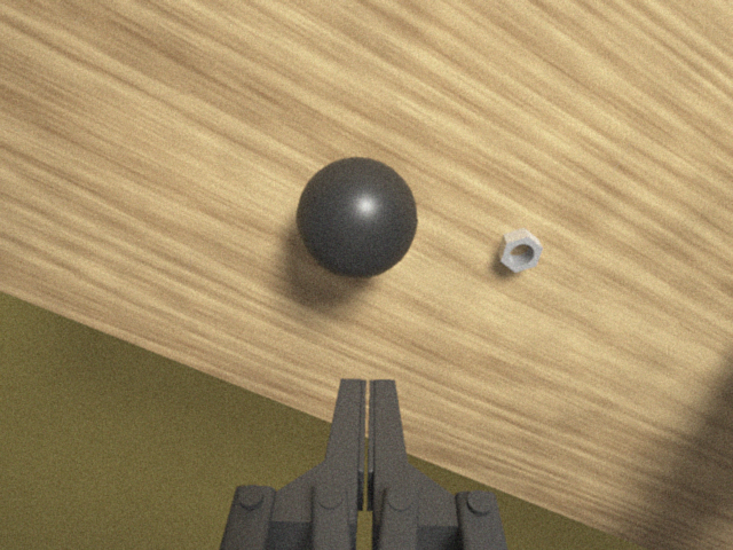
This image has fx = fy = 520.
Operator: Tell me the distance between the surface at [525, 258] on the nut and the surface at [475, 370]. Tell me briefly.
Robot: I get 8.8 cm.
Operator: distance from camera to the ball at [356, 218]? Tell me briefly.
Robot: 21.4 cm.
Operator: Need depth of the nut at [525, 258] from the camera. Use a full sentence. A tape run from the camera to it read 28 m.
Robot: About 27.9 cm, going by the photo. Is 28 m a typo?
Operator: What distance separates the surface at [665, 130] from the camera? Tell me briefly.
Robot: Depth: 24.4 cm.
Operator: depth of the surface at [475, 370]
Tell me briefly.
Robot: About 33 cm.
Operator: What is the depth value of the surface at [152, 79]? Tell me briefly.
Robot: Around 23.8 cm.
